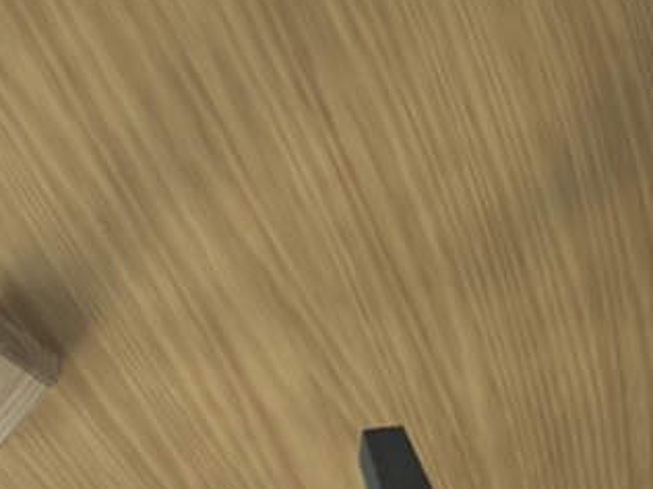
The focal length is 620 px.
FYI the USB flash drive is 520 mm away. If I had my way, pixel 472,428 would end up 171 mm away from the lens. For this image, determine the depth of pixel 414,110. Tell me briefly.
Roughly 147 mm from the viewpoint.
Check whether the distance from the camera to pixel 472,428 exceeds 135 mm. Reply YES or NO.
YES
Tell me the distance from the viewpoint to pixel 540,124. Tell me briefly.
I'd estimate 154 mm.
